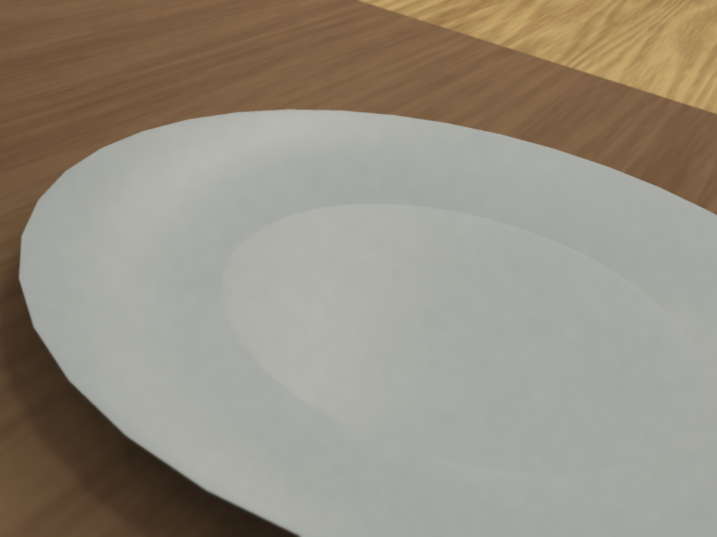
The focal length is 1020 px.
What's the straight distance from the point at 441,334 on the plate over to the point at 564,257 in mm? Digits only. 72
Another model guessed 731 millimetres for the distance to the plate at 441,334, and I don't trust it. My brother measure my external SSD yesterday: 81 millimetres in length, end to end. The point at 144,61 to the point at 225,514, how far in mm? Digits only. 265
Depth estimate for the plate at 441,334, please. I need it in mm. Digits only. 264
